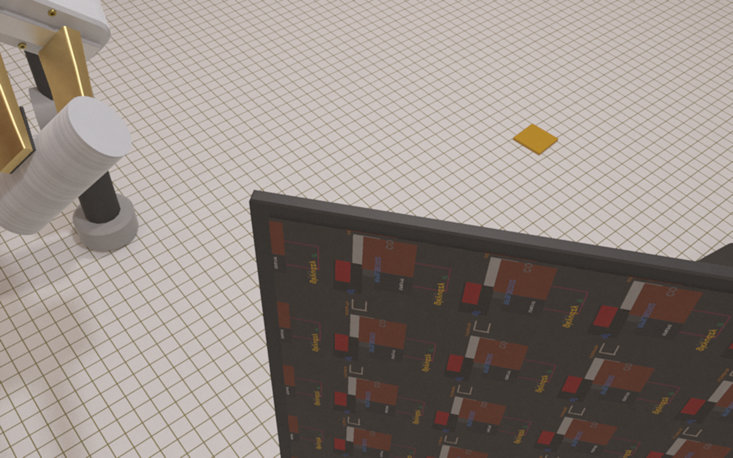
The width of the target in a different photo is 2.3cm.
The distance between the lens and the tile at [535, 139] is 100cm.
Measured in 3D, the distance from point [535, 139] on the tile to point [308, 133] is 32cm.
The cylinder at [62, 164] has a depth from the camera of 37cm.
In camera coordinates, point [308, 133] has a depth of 100cm.
